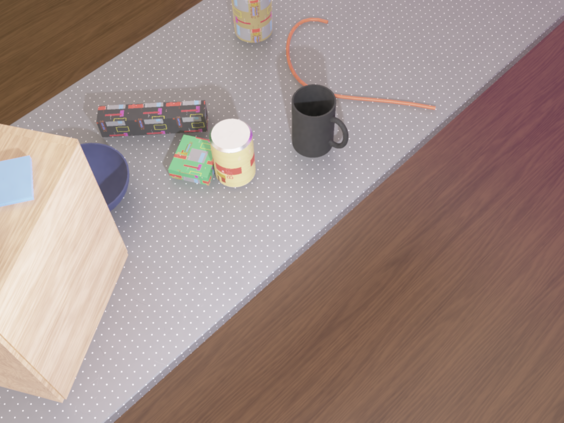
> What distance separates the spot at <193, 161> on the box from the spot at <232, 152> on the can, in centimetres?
approximately 12 cm
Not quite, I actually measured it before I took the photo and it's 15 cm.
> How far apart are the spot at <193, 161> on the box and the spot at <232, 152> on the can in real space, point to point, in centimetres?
15 cm
